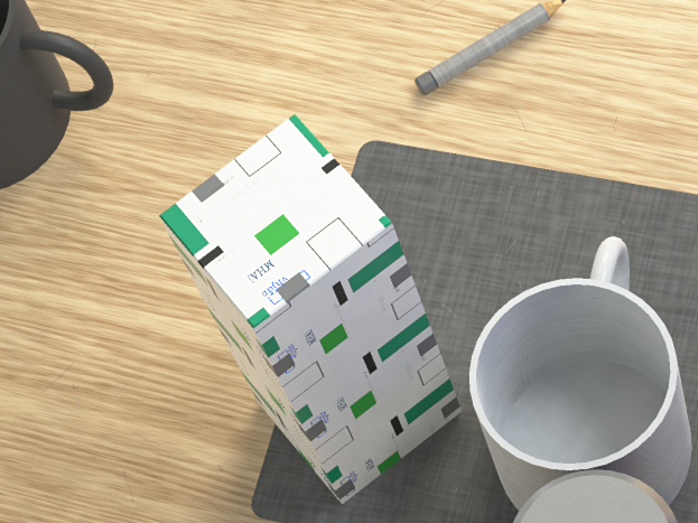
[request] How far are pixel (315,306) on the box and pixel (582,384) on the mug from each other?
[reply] About 20 centimetres
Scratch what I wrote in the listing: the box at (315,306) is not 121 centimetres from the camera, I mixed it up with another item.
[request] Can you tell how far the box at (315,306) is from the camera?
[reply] About 118 centimetres
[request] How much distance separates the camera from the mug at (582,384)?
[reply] About 134 centimetres
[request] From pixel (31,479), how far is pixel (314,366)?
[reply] About 21 centimetres
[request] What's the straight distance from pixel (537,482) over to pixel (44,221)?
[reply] About 32 centimetres
